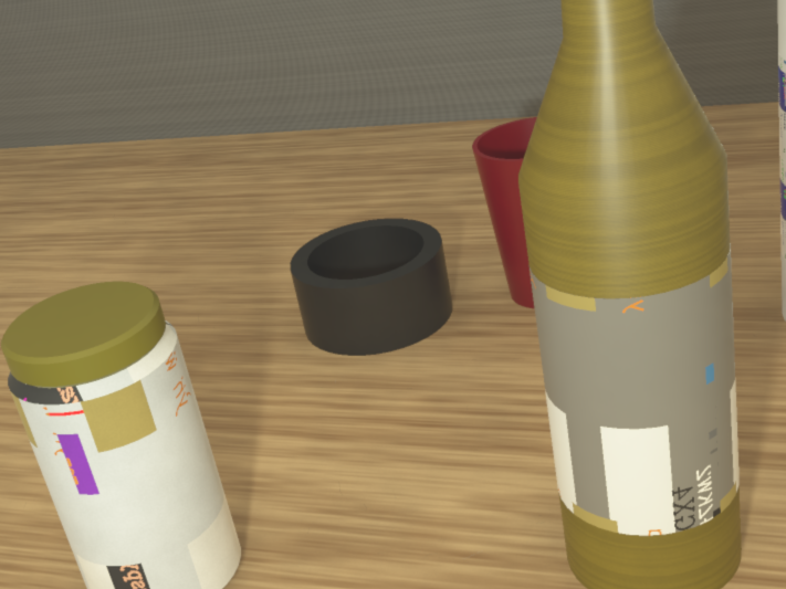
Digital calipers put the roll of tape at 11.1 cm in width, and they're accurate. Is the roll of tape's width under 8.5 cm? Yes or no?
no
